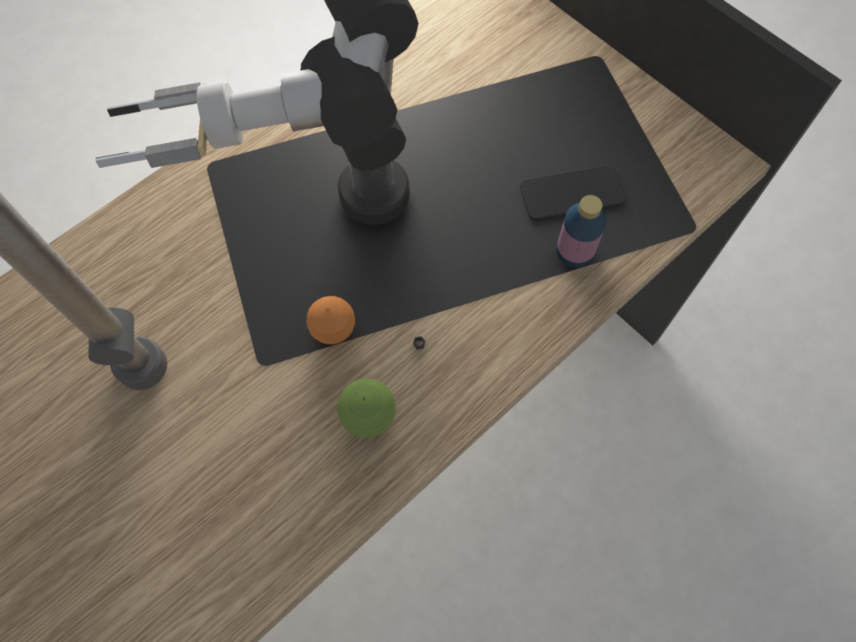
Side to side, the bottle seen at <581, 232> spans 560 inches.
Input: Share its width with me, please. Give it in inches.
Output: That 560 inches doesn't fit this picture. I'd estimate 2 inches.
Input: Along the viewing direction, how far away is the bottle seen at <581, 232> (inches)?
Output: Roughly 41 inches from the viewpoint.
